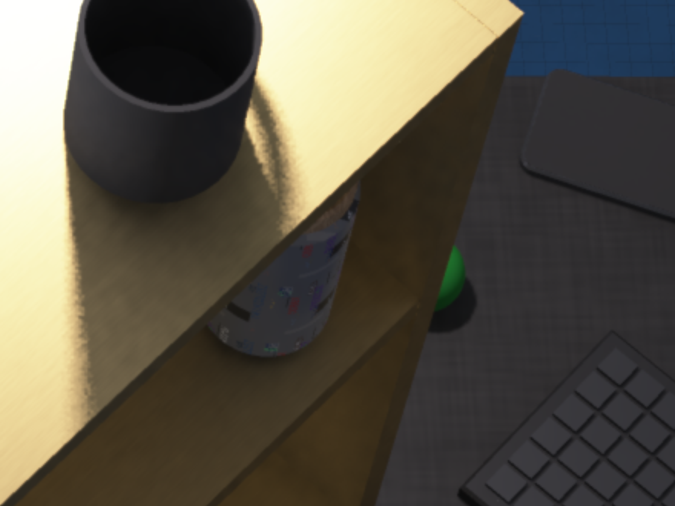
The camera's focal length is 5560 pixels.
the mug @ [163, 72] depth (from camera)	2.44 m
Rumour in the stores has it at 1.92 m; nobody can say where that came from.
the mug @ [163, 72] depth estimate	2.44 m
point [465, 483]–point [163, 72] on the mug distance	0.58 m
